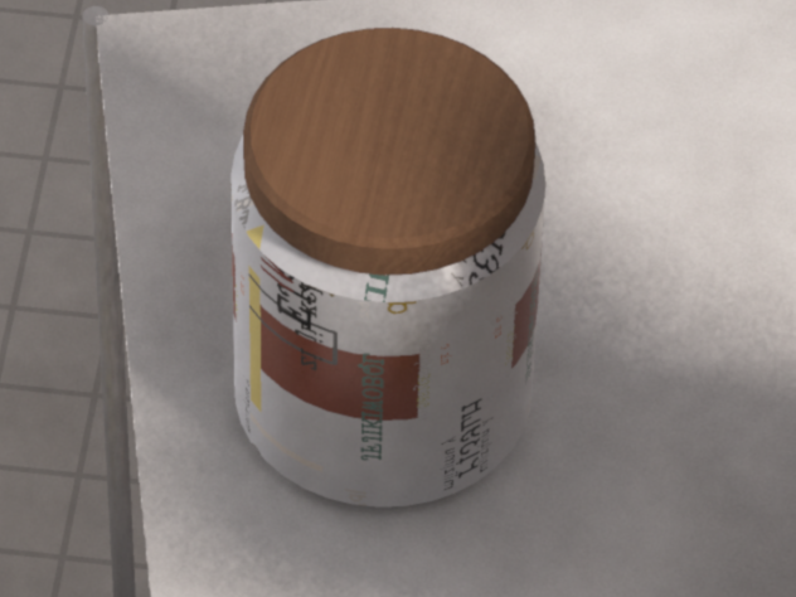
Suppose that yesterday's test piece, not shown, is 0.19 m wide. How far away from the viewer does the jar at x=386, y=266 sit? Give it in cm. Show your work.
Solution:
Real size ≈ 8.3 cm
Edges: (233, 267), (539, 267)
Apparent size = 539 - 233 = 306 px
Focal length ≈ 4620 px
Depth = focal length × real size / apparent size = 4620 × 8.3 / 306 = 125.3 cm
